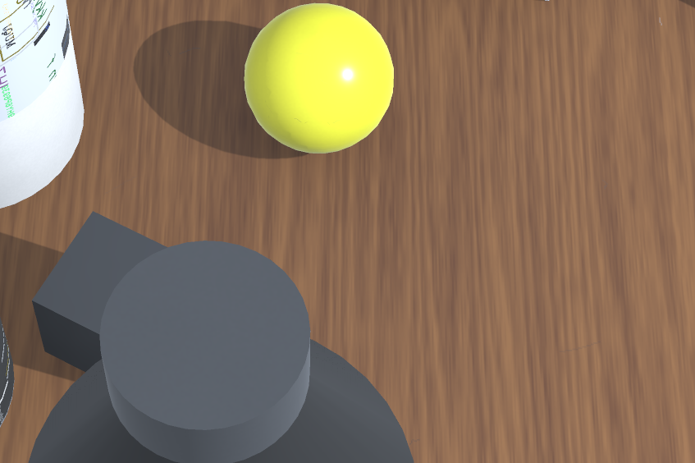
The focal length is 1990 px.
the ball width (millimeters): 39
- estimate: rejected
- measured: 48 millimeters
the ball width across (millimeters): 48
